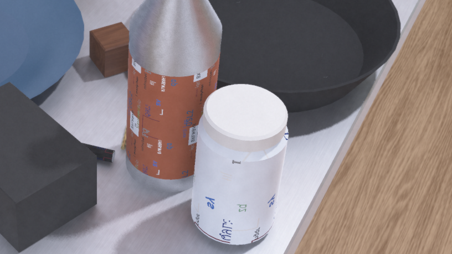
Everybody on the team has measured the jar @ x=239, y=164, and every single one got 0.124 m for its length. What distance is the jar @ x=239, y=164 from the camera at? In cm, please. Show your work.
True size = 12.4 cm (as stated)
Edges: (224, 243), (250, 85)
Apparent size = sqrt((250 - 224)**2 + (243 - 85)**2) = 160 px
Focal length ~ 950 px
Distance = focal length * true size / apparent size = 950 * 12.4 / 160 = 73.6 cm
